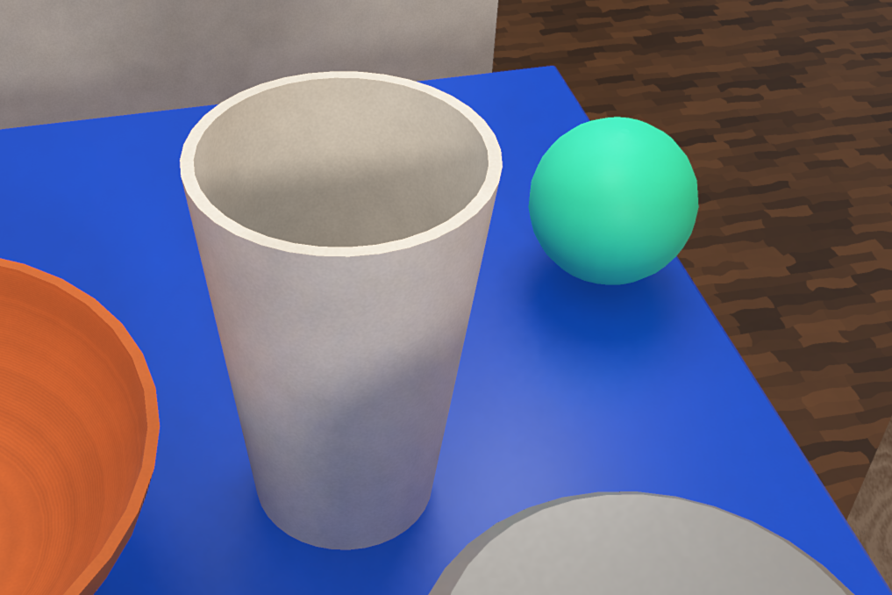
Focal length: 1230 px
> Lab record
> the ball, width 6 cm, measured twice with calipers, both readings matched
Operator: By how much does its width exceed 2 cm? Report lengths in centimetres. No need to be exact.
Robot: 4 cm
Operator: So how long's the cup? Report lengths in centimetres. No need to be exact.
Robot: approx. 14 cm
